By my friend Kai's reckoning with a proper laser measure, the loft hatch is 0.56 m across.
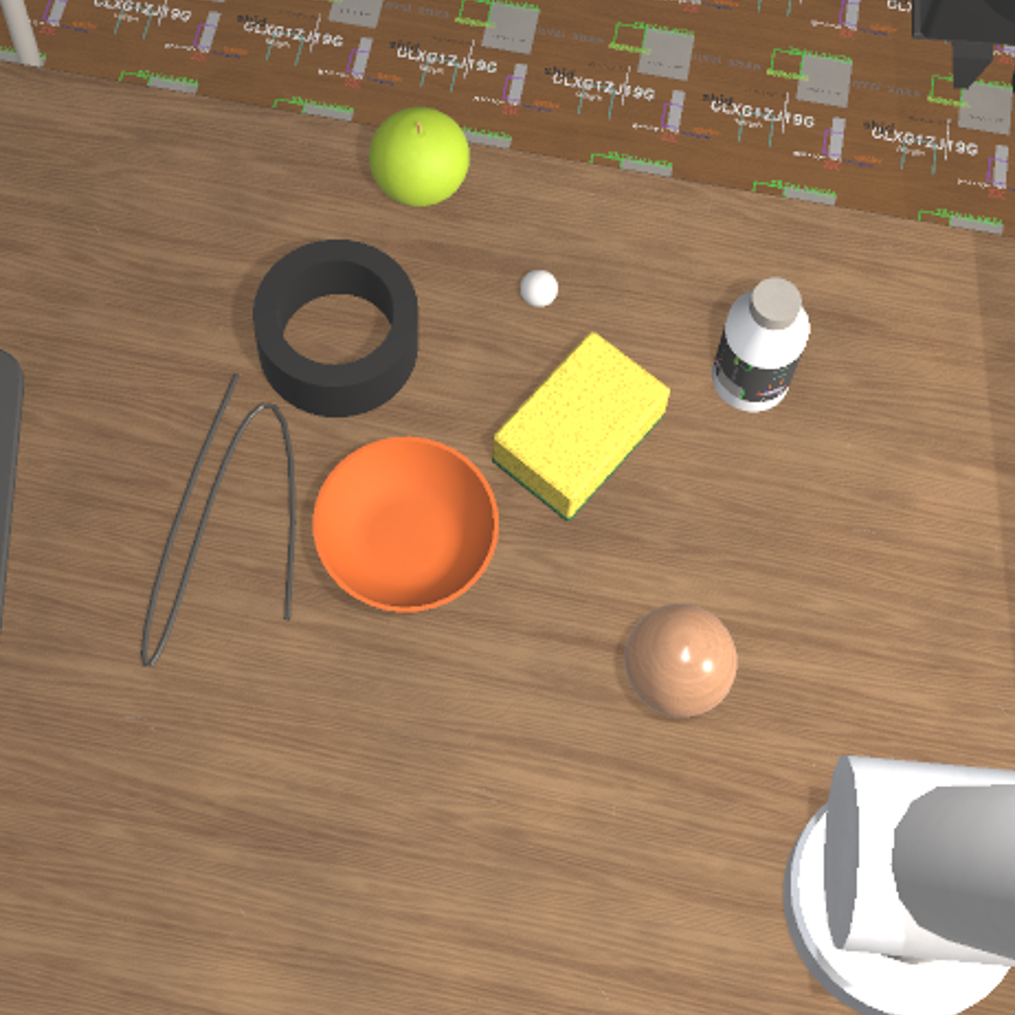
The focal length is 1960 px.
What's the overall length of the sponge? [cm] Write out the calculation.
Distance from the camera ≈ 124.1 cm
Edges: (524, 487), (635, 362)
Size in pixels = √((635 - 524)² + (487 - 362)²) = 167 px
Physical size = distance from the camera · size in pixels / focal length = 124.1 · 167 / 1960 = 10.6 cm
